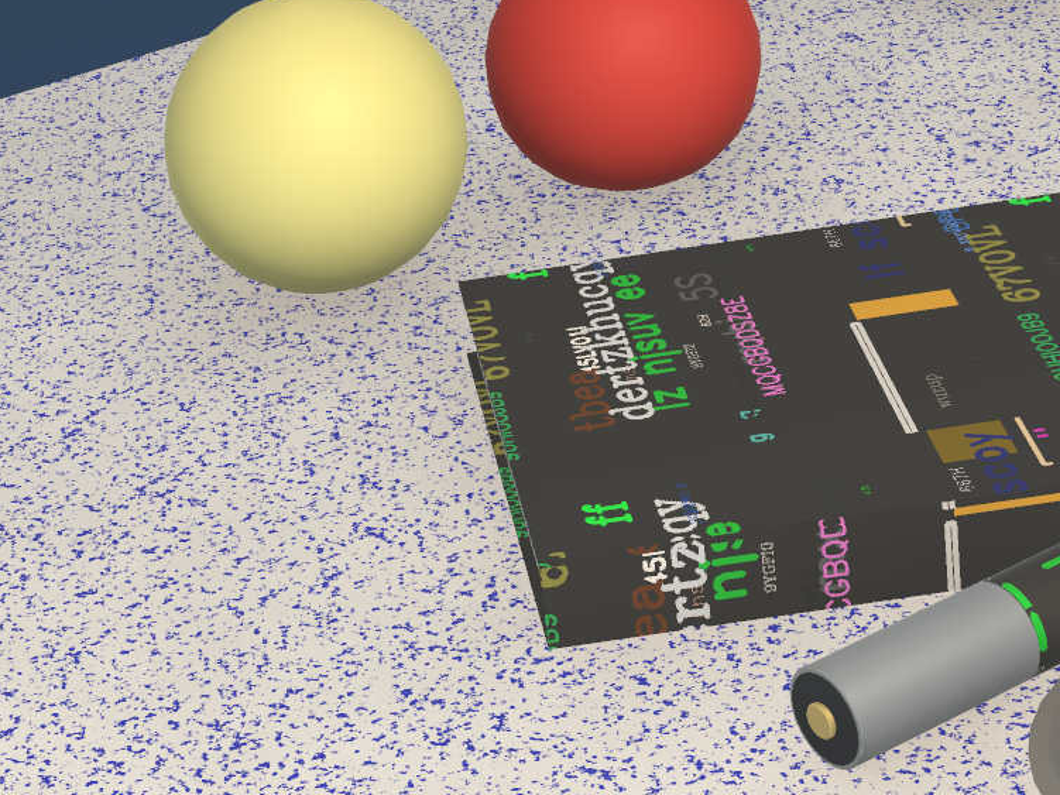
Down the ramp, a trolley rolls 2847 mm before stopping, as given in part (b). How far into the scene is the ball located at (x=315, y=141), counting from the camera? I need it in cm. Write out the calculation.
Physical size: about 6.5 cm
Opposite edges: (175, 85), (454, 197)
Size in pixels = sqrt((454 - 175)^2 + (197 - 85)^2) = 301 px
Focal length: about 3430 px
Distance from the camera = focal length * physical size / size in pixels = 3430 * 6.5 / 301 = 74.1 cm
